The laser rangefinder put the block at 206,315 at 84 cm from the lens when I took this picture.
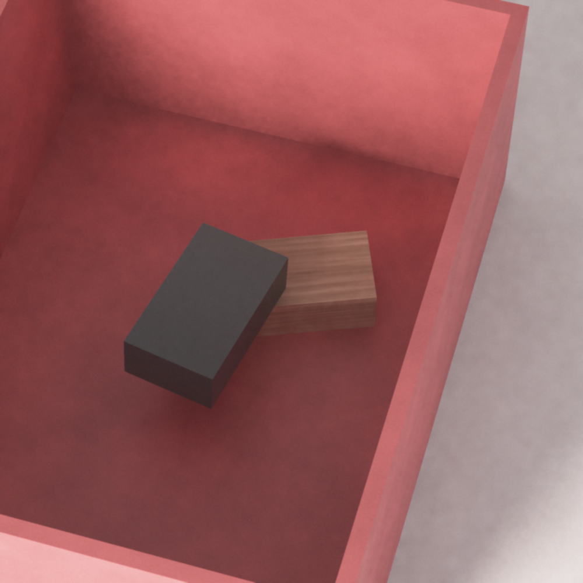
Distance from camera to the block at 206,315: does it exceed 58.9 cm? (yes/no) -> yes
